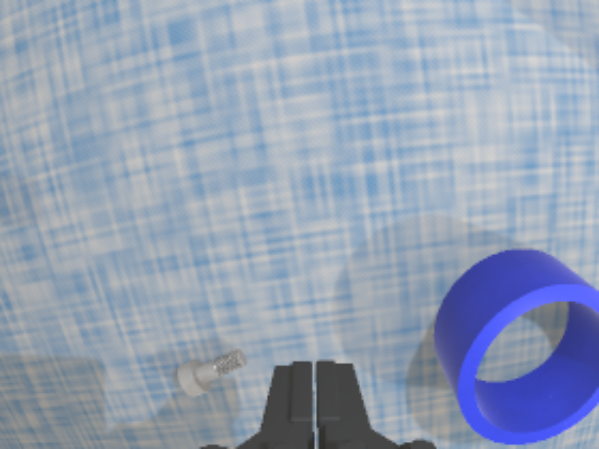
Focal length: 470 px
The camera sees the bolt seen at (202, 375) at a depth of 23.4 centimeters.
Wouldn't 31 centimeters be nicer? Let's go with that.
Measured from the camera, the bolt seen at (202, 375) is 23.4 centimeters away.
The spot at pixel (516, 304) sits 18.5 centimeters from the camera.
